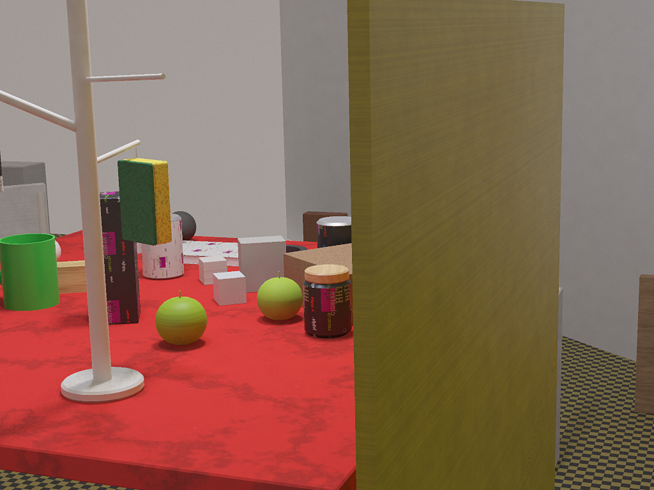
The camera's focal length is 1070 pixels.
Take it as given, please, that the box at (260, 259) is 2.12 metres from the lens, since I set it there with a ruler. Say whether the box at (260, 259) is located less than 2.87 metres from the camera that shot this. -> Yes
